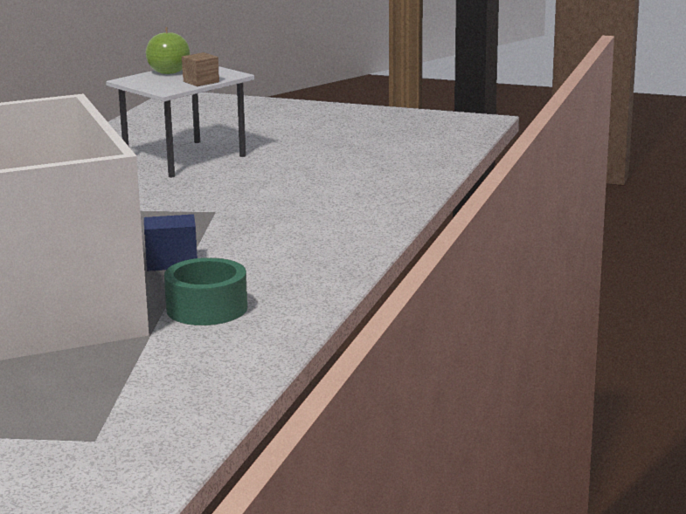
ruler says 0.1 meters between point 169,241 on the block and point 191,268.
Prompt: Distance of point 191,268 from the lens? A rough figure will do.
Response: ~1.6 meters

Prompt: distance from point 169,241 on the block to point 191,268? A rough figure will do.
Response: 0.1 meters

